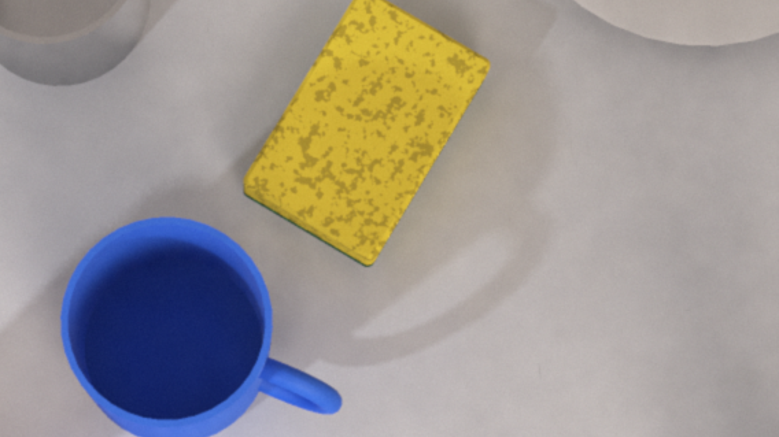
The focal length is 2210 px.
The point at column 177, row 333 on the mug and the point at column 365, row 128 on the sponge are 12.7 centimetres apart.
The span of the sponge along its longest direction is 11 centimetres.
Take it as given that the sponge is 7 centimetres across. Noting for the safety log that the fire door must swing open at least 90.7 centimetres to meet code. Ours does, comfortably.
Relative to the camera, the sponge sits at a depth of 100.4 centimetres.
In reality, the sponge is 7 centimetres wide.
